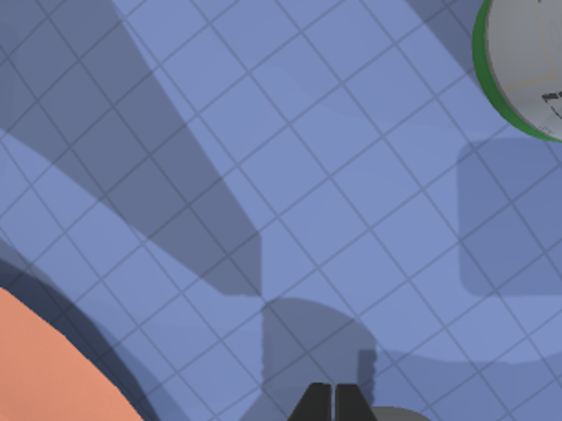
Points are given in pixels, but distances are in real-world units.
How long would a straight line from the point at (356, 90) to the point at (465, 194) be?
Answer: ~3.9 cm
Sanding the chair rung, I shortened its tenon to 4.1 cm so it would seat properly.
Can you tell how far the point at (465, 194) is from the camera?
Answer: ~14.6 cm
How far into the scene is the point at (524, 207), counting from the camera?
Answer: ~14.4 cm
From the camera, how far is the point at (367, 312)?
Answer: ~15.3 cm
